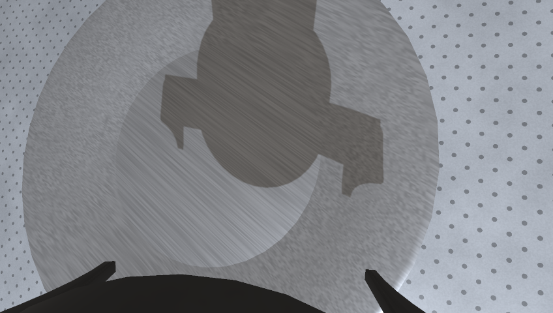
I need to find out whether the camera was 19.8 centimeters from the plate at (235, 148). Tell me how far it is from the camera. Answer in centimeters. 15.2 centimeters
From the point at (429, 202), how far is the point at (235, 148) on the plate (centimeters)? 10.5 centimeters
